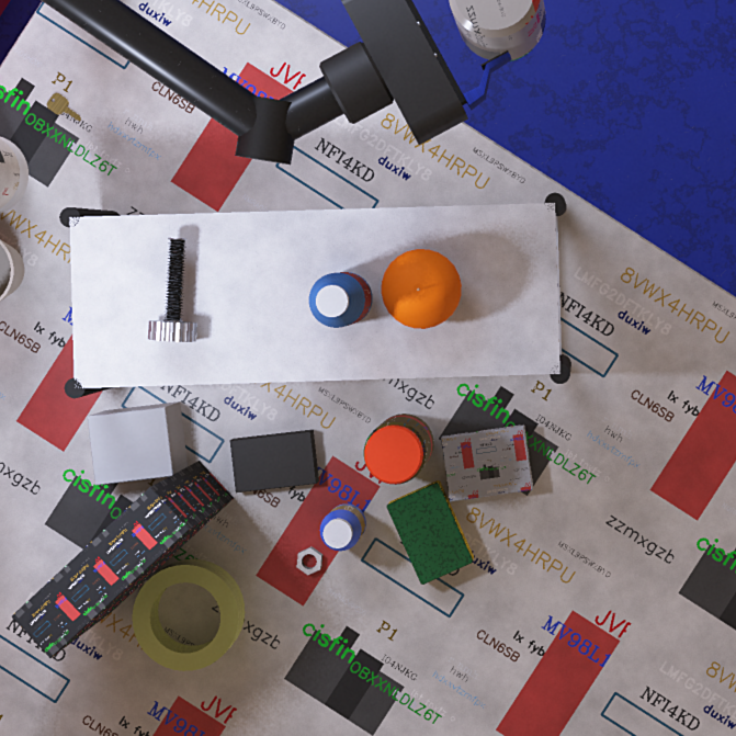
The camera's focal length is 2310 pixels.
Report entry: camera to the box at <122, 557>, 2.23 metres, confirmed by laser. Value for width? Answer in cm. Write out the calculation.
Distance from the camera = 223.0 cm (given)
Endpoints: (100, 533), (144, 580)
Size in the image = √((144 - 100)² + (580 - 533)²) = 64 px
Actual size = distance from the camera · size in the image / focal length = 223.0 · 64 / 2310 = 6.2 cm
